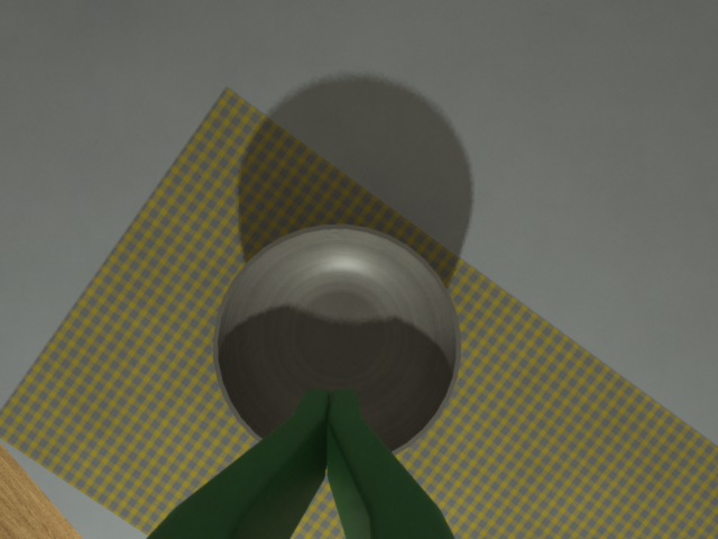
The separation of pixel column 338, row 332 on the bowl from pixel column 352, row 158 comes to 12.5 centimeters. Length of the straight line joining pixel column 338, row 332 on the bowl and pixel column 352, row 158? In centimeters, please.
12.5 centimeters
